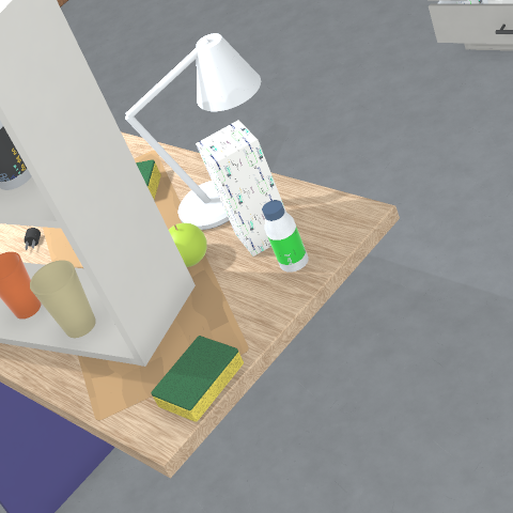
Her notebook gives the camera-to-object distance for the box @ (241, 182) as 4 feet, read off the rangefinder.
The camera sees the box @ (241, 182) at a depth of 4 feet.
